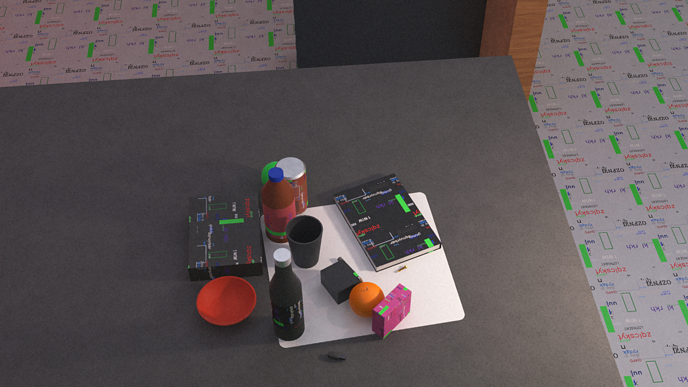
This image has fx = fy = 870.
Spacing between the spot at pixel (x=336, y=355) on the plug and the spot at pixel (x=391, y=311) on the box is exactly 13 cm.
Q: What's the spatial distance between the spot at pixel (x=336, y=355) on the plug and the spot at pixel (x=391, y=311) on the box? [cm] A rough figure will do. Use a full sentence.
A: Measured in 3D, the distance from the spot at pixel (x=336, y=355) on the plug to the spot at pixel (x=391, y=311) on the box is 13 cm.
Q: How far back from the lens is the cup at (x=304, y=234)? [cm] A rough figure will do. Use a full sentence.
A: Measured from the camera, the cup at (x=304, y=234) is 173 cm away.
